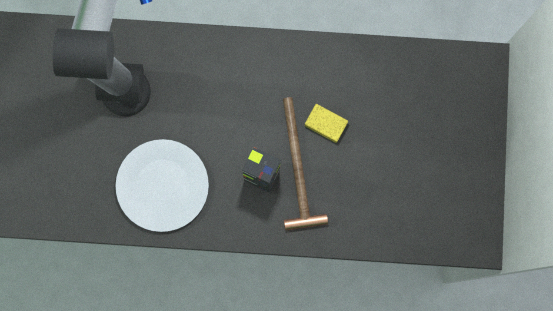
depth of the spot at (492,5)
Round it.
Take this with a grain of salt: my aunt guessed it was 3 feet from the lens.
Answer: It's 13 feet away.
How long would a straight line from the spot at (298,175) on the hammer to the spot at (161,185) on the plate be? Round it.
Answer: The distance is about 1 foot.
